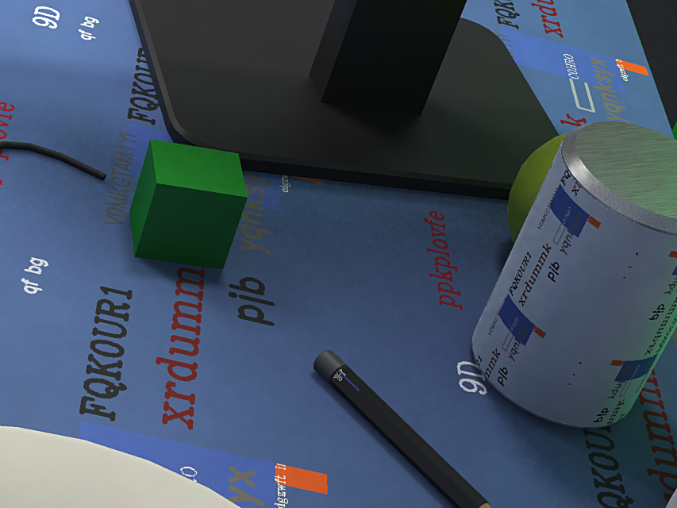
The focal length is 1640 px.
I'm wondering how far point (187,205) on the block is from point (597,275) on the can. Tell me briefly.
About 16.8 centimeters apart.
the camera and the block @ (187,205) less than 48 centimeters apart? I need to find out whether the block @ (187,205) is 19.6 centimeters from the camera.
No.
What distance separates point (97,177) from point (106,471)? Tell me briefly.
About 19.9 centimeters, straight-line.
